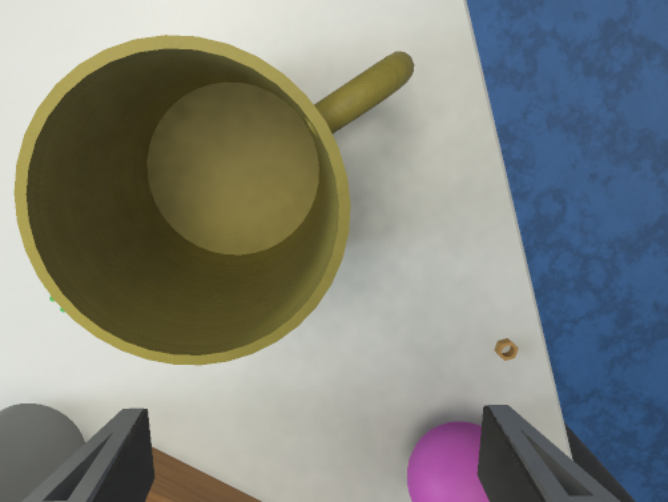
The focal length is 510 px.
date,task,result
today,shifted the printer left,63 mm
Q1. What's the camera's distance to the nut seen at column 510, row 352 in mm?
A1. approx. 272 mm

